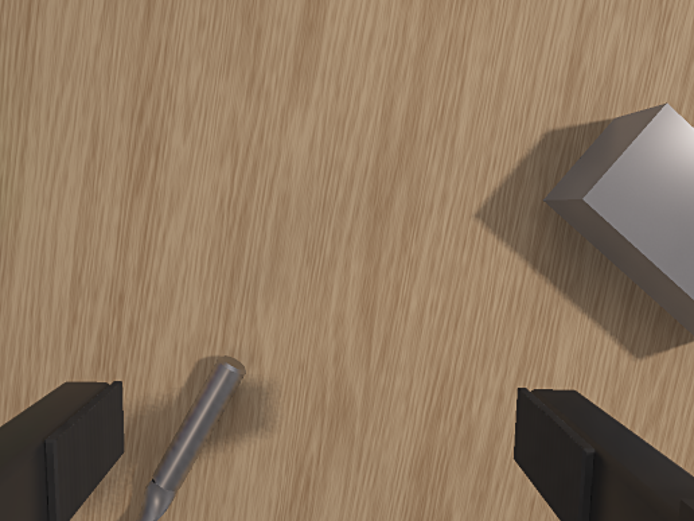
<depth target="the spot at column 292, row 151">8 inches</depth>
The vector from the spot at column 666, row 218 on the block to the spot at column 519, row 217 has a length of 1.9 inches.
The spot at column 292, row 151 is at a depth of 8 inches.
